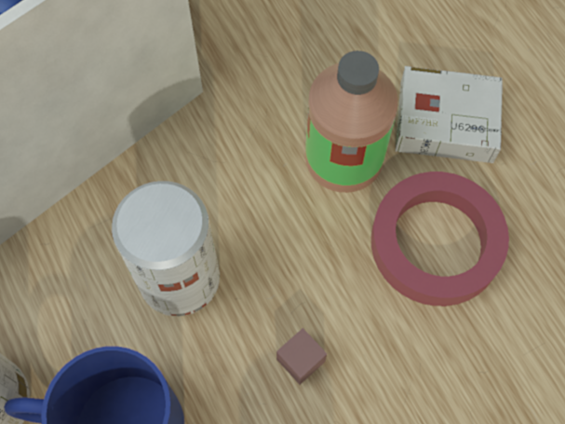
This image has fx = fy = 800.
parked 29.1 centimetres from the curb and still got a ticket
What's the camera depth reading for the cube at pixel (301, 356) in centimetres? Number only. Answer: 61.2
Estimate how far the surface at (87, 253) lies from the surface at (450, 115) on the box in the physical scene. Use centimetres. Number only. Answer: 33.2
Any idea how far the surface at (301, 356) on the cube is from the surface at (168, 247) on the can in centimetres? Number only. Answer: 14.2
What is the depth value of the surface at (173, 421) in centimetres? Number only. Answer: 55.5
